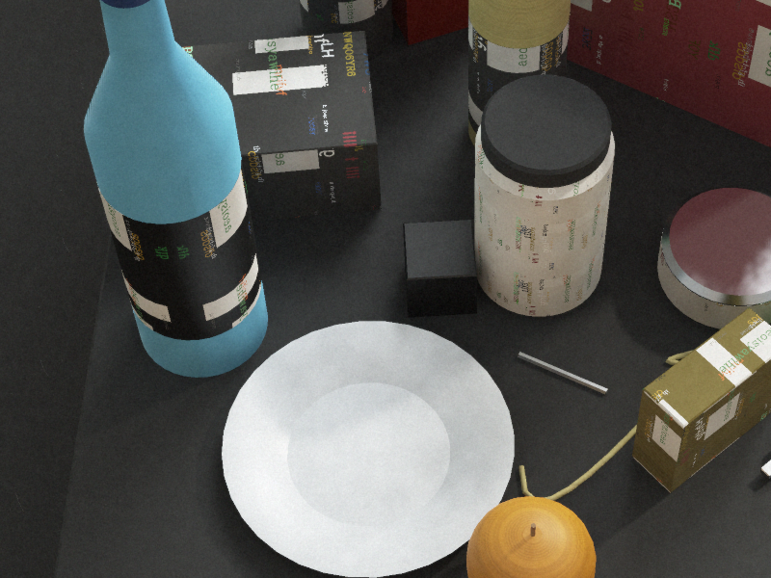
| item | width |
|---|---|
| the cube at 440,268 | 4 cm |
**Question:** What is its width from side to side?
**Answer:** 4 cm

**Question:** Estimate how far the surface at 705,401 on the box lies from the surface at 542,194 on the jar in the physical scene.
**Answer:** ~14 cm

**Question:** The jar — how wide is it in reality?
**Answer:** ~7.4 cm

